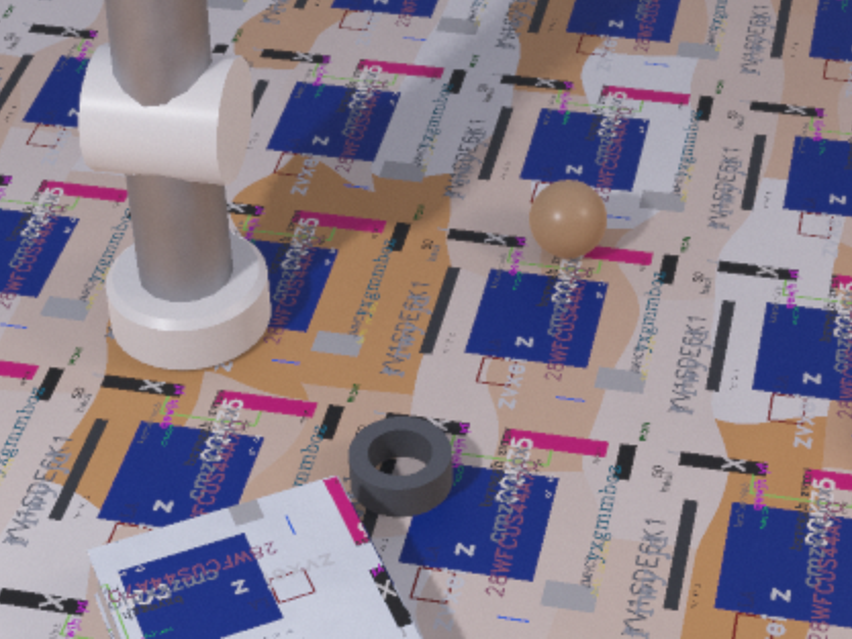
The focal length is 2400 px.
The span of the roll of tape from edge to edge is 1.9 inches.
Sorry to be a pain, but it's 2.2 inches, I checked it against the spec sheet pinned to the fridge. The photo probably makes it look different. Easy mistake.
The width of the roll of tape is 2.2 inches.
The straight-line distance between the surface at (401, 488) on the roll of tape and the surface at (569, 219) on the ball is 9.3 inches.
